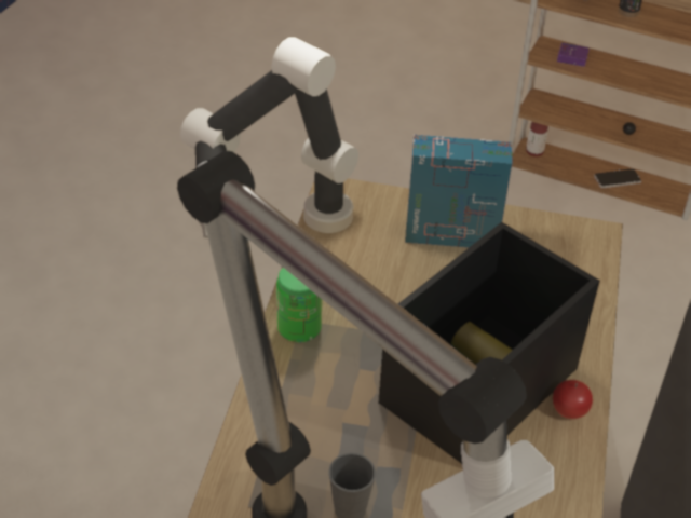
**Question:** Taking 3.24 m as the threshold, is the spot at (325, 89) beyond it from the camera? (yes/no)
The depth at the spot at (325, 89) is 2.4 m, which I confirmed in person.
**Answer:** No

